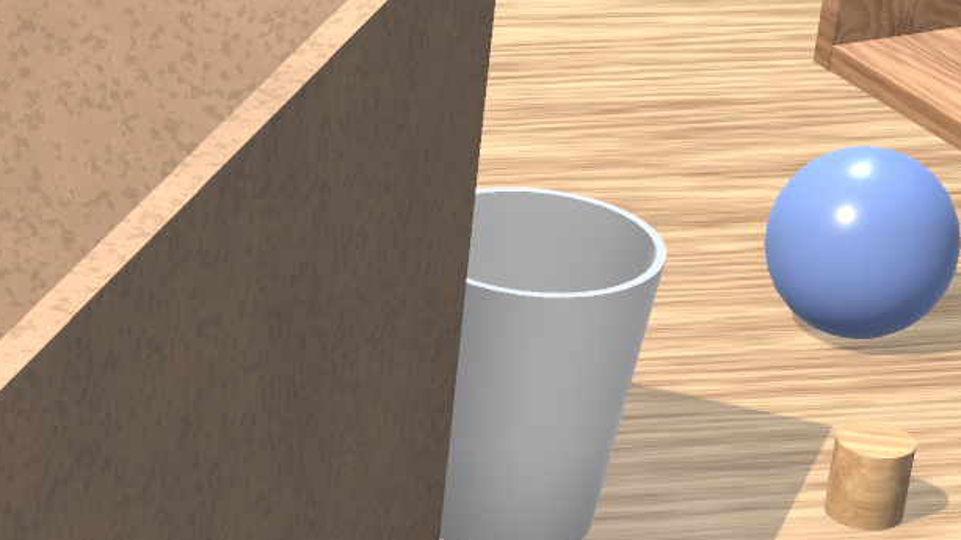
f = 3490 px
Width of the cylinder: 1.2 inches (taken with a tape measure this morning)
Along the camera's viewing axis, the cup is 51.4 inches out.
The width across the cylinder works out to 1.2 inches.
